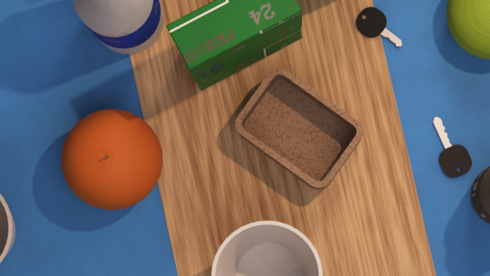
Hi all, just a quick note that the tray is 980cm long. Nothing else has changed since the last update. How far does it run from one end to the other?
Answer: Roughly 9cm. The 980cm figure must have the wrong number or unit.
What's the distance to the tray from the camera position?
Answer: 157cm
